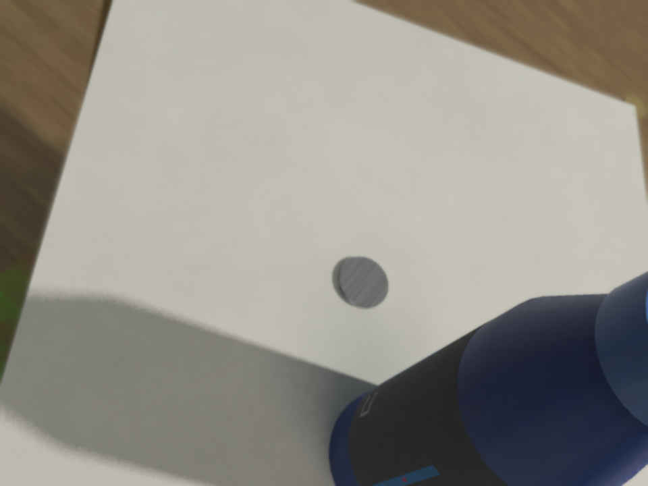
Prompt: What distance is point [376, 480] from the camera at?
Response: Depth: 8.1 inches.

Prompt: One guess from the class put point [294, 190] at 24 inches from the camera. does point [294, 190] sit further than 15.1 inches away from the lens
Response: no

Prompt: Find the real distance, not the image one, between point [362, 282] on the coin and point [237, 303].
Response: Looks like 1.7 inches.

